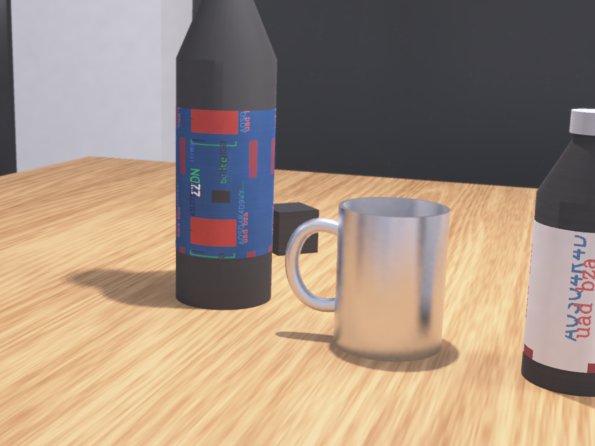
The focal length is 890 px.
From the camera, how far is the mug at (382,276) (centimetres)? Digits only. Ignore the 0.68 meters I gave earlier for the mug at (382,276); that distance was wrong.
56.4
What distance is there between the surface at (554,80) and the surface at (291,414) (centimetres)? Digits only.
398.5
